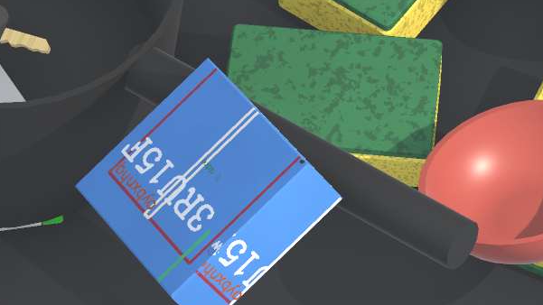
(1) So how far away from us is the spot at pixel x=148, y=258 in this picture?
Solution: Around 158 centimeters.
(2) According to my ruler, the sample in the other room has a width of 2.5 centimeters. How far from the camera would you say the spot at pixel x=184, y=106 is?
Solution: Around 161 centimeters.
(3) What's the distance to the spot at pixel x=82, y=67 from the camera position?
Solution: Around 175 centimeters.
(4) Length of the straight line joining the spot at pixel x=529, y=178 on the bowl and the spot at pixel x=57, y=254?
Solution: Around 21 centimeters.
